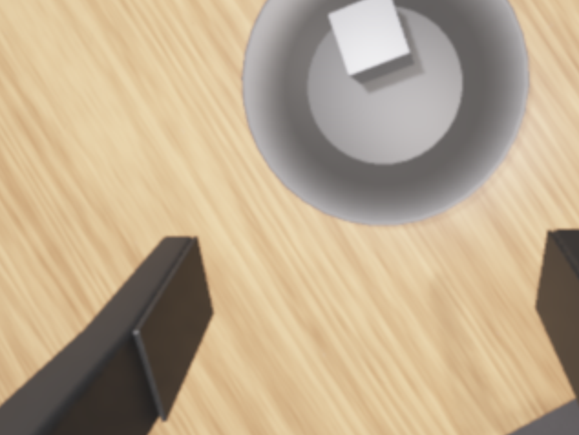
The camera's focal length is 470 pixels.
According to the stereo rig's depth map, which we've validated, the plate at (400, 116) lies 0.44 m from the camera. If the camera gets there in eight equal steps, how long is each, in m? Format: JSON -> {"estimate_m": 0.055}
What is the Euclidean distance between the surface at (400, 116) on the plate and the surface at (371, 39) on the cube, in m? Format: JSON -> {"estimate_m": 0.086}
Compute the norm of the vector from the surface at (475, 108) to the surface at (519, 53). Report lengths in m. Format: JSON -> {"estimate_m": 0.062}
